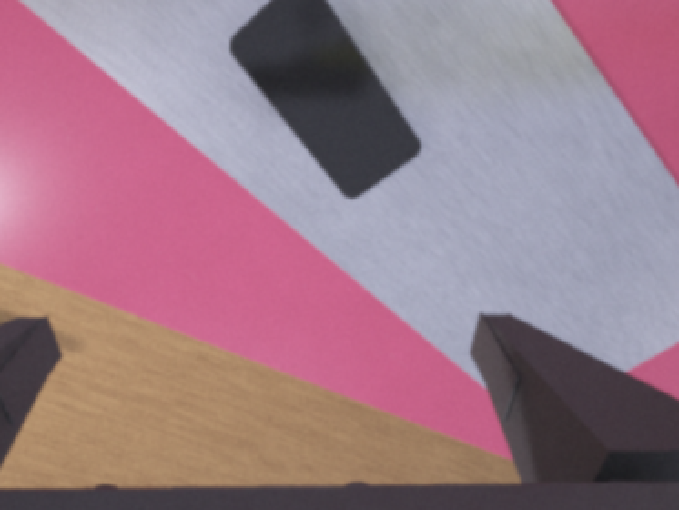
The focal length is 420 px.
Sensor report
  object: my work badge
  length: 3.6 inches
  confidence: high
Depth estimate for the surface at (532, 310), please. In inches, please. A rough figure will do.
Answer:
about 16 inches
